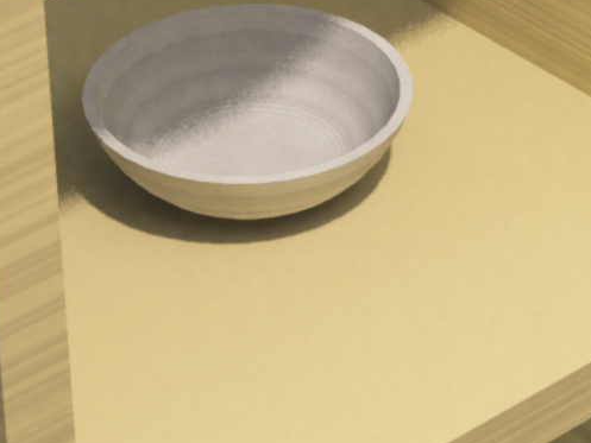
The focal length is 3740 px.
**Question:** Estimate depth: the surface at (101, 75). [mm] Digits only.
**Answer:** 912

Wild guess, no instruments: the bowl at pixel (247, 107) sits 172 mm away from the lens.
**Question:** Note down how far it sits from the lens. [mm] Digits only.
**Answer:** 934

